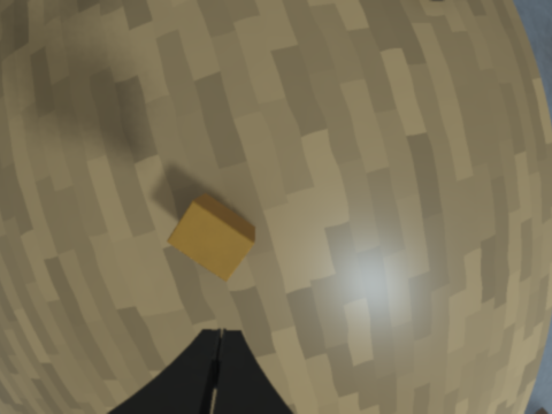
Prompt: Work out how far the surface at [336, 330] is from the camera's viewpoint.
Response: 26.3 cm.

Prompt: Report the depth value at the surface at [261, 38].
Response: 22.1 cm.

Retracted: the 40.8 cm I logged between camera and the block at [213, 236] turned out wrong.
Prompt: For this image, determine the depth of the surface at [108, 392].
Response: 26.4 cm.

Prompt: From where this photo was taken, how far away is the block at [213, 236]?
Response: 19.2 cm.

